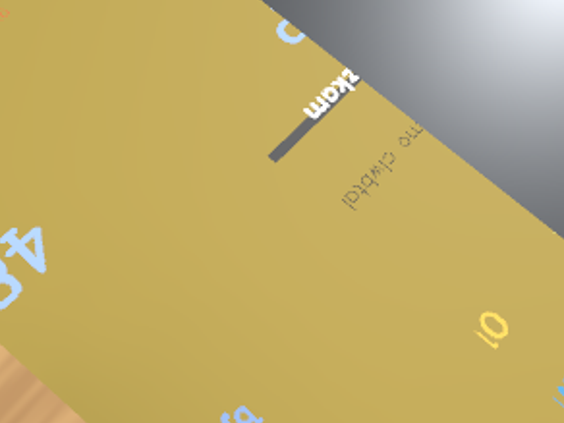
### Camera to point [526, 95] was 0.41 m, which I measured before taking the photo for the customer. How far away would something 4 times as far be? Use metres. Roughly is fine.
1.64 m.

